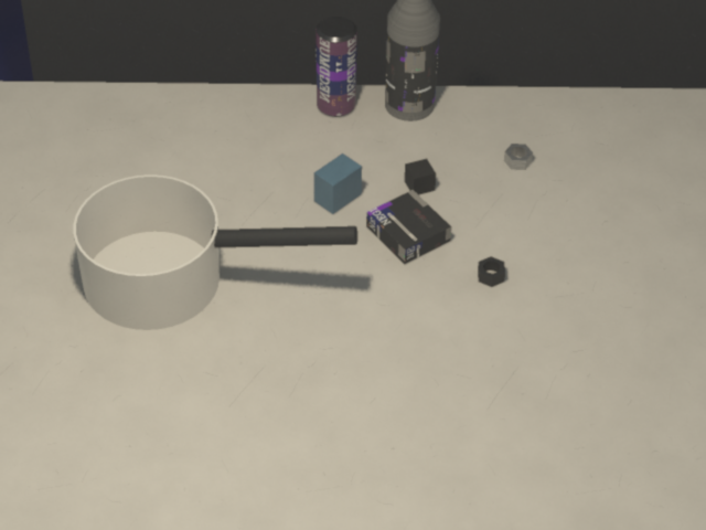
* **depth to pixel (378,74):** 2.74 meters.
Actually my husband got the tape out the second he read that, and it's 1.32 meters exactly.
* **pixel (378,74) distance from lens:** 1.32 meters.
